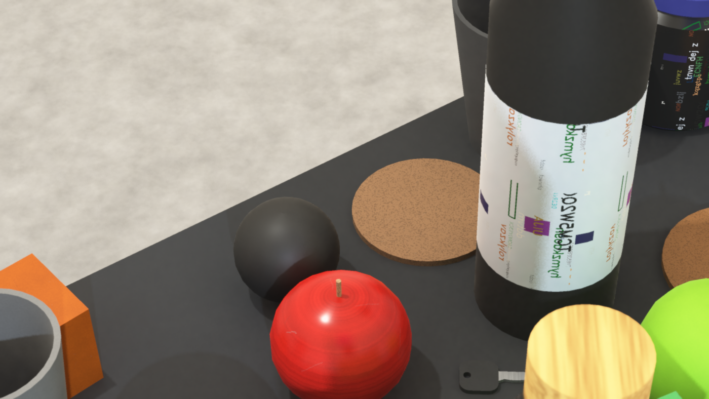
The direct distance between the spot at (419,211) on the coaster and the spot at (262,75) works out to 1.537 m.
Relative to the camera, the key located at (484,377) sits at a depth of 0.728 m.
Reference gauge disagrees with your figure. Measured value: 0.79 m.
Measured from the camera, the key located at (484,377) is 0.79 m away.
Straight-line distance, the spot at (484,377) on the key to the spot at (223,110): 1.711 m.
